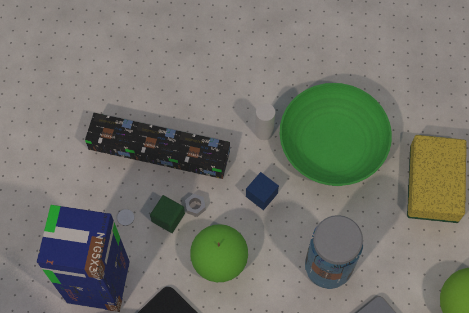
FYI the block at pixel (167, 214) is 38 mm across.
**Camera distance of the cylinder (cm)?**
Approximately 125 cm.

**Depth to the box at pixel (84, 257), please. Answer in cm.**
Approximately 103.1 cm.

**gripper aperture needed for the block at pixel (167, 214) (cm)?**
3.8 cm.

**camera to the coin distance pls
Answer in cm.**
Approximately 126.3 cm.

